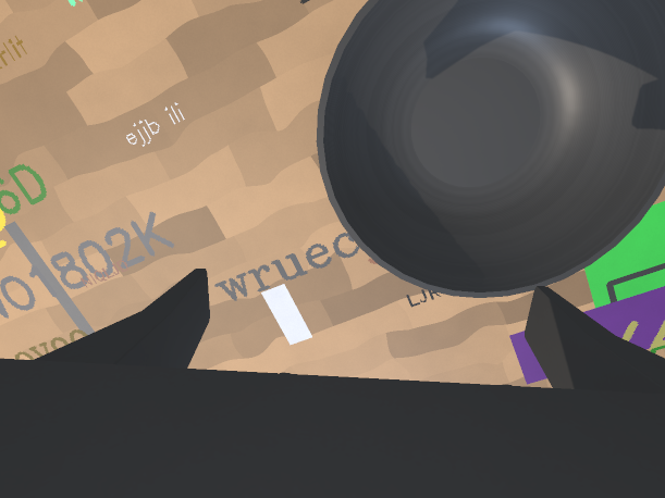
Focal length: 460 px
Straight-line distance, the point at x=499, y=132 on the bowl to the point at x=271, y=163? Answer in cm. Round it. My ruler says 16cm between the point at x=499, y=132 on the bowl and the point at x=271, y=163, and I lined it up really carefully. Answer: 16cm
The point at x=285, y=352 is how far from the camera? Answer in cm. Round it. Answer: 40cm
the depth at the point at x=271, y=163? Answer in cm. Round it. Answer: 34cm
